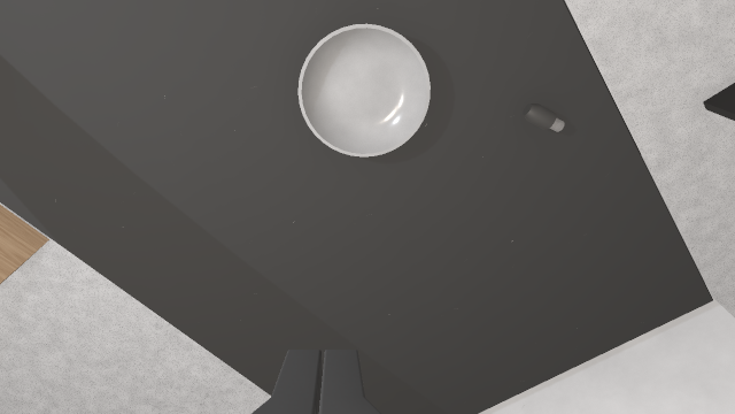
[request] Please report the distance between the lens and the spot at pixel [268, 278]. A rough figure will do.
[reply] Approximately 49 cm
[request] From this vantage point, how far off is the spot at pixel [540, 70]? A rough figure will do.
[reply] Approximately 38 cm
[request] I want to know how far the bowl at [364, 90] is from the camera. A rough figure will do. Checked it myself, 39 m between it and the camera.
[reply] 39 m can't be right. It looks like about 39 cm.
